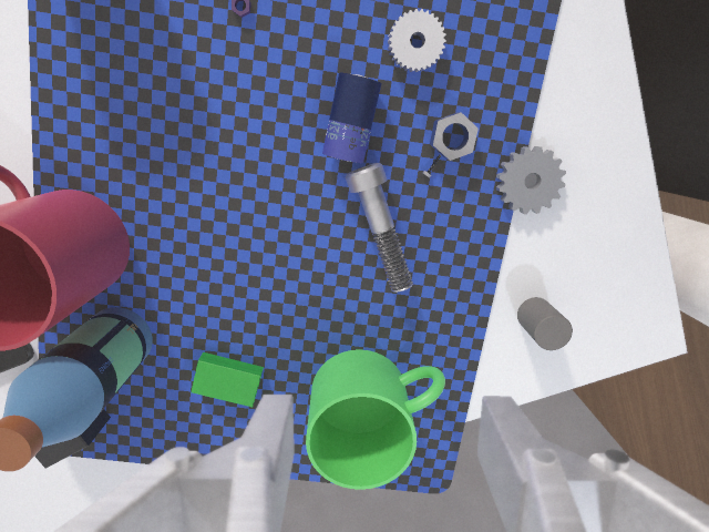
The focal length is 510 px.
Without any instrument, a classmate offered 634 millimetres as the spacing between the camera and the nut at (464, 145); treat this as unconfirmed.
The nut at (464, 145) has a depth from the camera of 399 millimetres.
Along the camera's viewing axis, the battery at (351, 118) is 375 millimetres out.
